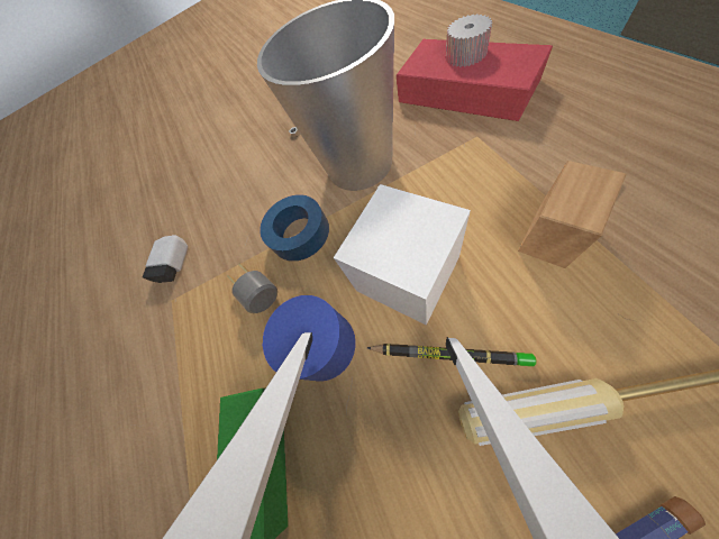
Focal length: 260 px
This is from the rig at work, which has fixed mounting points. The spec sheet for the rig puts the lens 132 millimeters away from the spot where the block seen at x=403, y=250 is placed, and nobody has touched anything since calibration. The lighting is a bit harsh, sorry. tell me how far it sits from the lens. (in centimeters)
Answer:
13.2cm
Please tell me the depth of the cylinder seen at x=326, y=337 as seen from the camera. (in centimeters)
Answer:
14cm
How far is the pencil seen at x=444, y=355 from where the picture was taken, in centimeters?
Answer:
15cm
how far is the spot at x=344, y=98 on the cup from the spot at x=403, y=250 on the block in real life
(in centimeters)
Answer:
9.1cm
